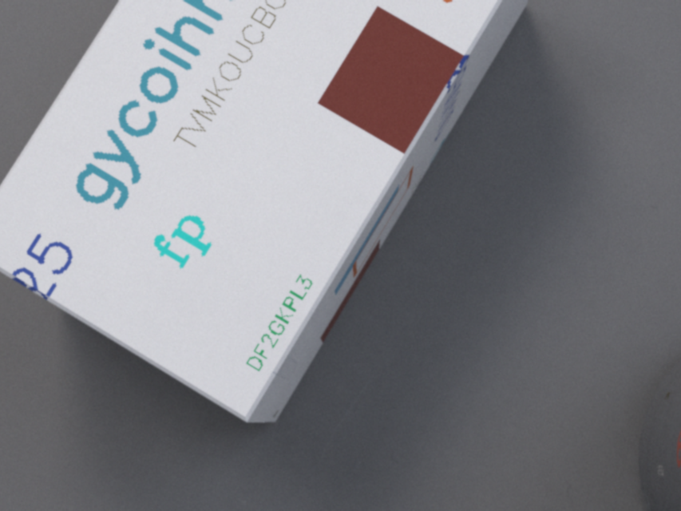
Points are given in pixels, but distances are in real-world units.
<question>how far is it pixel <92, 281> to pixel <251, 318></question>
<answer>3.3cm</answer>
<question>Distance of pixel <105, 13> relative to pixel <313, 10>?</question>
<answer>10.5cm</answer>
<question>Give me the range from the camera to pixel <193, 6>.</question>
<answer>25.9cm</answer>
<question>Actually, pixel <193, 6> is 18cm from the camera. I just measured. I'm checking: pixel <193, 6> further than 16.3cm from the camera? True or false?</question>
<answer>True</answer>
